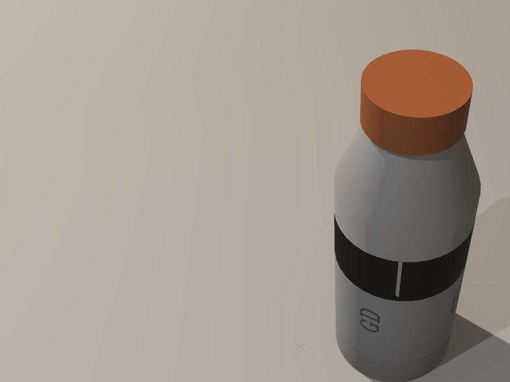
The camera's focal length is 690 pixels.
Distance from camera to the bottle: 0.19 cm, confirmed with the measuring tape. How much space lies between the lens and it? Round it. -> I think there's been a mix-up: it looks like 0.19 meters, not 0.19 cm.
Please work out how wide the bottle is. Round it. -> The bottle: about 0.04 meters.
